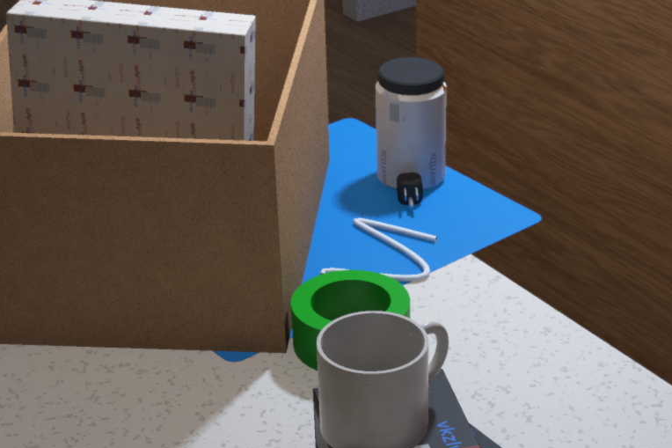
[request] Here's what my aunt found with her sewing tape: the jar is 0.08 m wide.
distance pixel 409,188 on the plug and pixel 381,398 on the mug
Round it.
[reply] Around 0.62 m
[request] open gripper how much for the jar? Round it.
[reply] 0.08 m
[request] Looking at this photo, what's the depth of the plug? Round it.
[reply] Around 1.75 m
